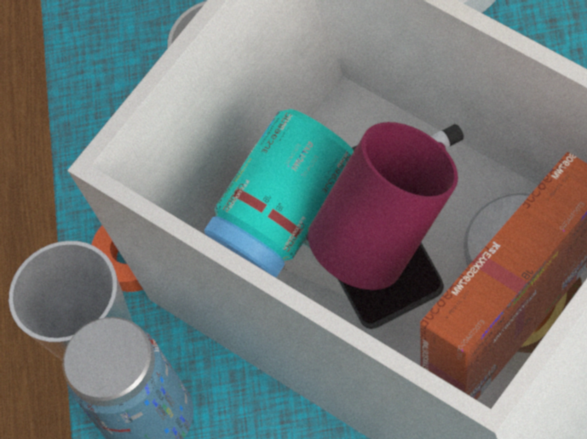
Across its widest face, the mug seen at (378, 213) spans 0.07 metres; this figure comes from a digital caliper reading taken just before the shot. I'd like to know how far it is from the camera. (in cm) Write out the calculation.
Physical span ≈ 7.0 cm (given)
Opposite edges: (337, 180), (427, 232)
Apparent span = sqrt((427 - 337)^2 + (232 - 180)^2) = 104 px
Focal length ≈ 2260 px
Depth = focal length * physical span / apparent span = 2260 * 7.0 / 104 = 152.1 cm
